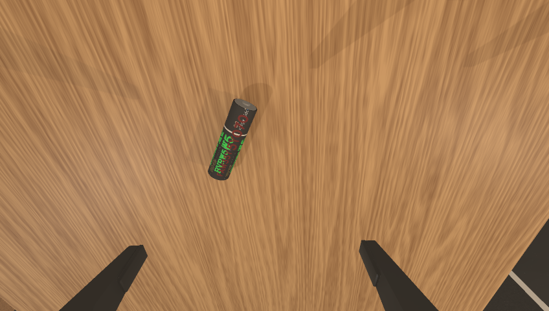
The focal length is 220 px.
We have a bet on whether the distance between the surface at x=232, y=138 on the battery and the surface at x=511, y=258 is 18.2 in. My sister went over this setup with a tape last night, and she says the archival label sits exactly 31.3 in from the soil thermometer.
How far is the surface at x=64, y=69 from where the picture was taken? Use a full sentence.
The distance between the lens and the surface at x=64, y=69 is 6.1 in.
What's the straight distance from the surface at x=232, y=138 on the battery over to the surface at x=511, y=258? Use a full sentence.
Between the surface at x=232, y=138 on the battery and the surface at x=511, y=258, the distance is 13.7 in.
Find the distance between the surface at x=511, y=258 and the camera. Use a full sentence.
The surface at x=511, y=258 has a depth from the camera of 10.1 in.
